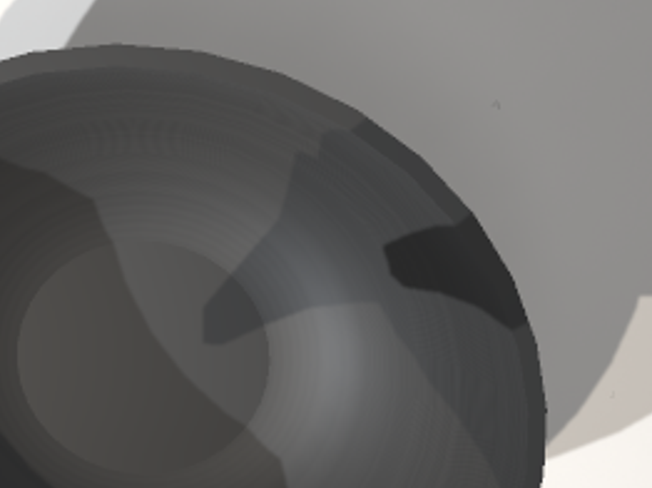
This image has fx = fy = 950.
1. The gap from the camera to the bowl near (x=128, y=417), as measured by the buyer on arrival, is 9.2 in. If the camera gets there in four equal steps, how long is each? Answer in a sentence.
That comes to 2.3 in.
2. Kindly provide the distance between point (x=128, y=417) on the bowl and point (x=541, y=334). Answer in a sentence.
The 3D distance between point (x=128, y=417) on the bowl and point (x=541, y=334) comes to 4.2 in.
